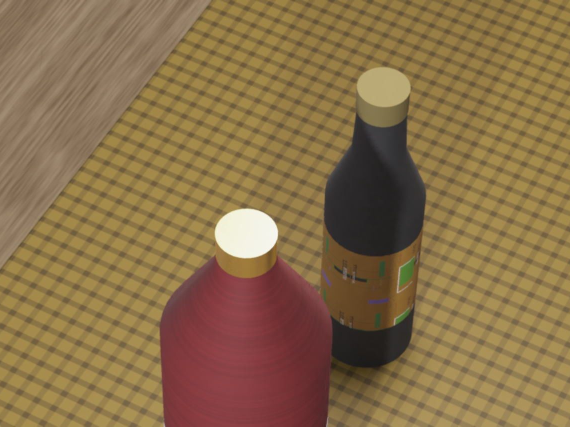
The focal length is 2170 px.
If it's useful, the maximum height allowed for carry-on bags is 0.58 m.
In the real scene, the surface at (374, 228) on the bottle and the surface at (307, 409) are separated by 0.187 m, point to point.
